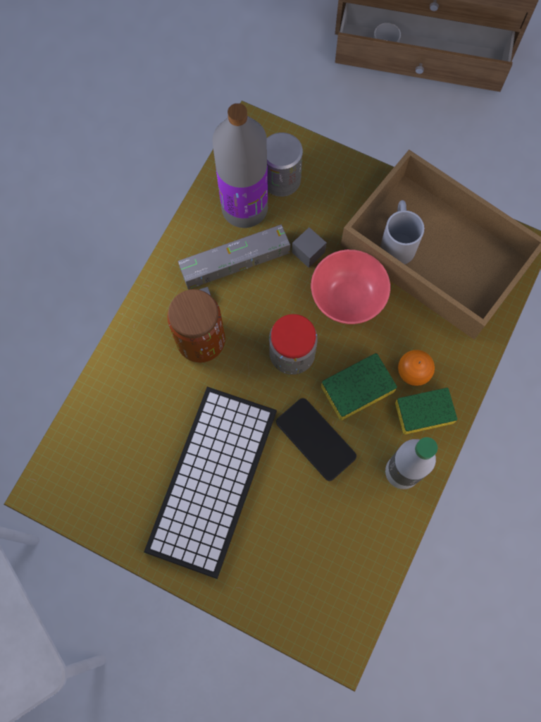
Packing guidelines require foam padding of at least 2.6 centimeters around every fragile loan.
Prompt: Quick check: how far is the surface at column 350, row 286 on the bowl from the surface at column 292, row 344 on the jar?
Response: 21 centimeters

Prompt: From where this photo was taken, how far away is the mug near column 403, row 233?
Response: 149 centimeters

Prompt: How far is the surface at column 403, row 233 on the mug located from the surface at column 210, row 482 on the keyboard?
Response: 58 centimeters

